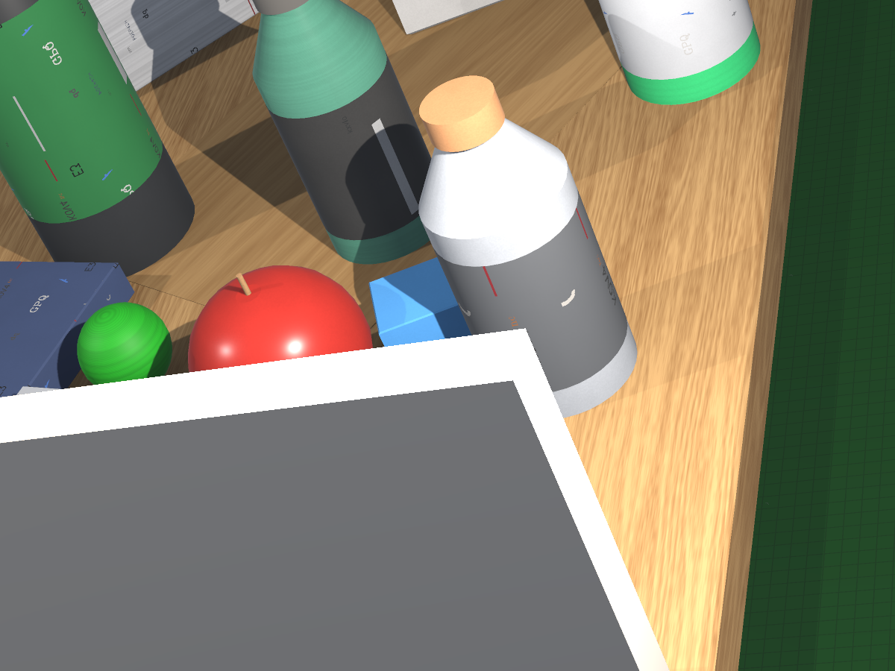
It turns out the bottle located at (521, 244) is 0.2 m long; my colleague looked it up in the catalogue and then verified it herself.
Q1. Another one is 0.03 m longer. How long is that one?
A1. 0.23 m

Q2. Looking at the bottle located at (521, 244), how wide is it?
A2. 0.081 m

